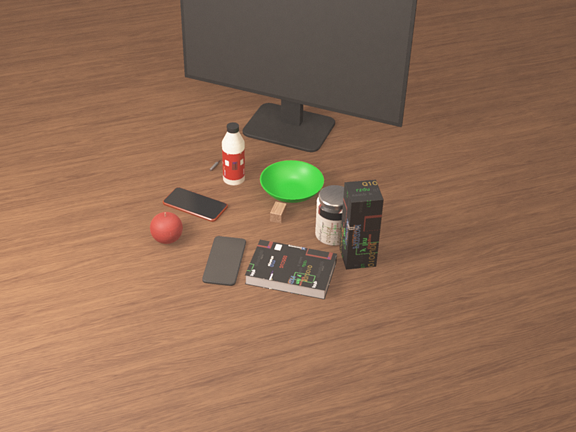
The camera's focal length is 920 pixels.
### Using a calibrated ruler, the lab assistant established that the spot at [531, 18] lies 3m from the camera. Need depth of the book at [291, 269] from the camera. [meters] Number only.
2.02

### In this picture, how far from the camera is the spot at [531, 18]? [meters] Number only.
3

